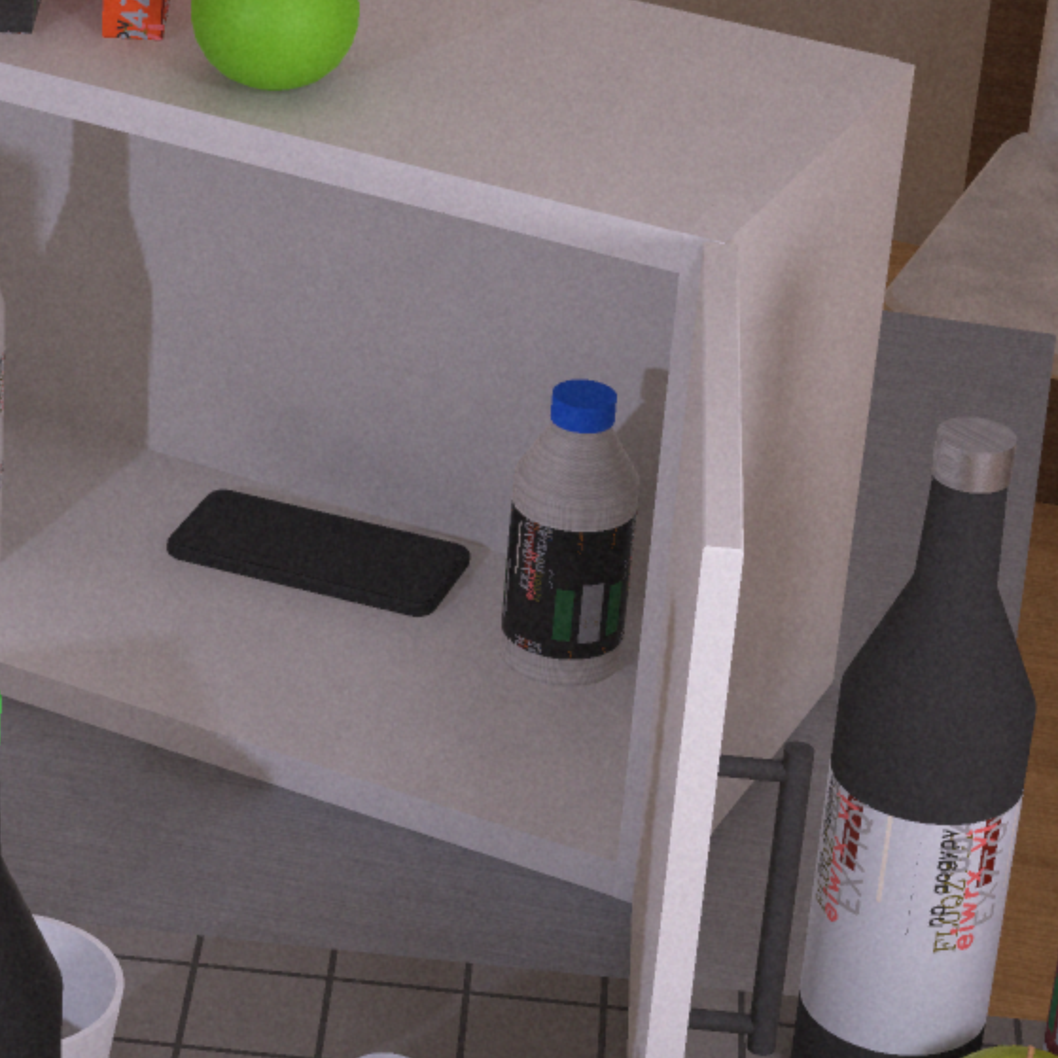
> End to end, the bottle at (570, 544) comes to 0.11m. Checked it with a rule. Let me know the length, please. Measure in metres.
0.11m
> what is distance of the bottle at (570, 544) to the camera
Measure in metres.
1.34m
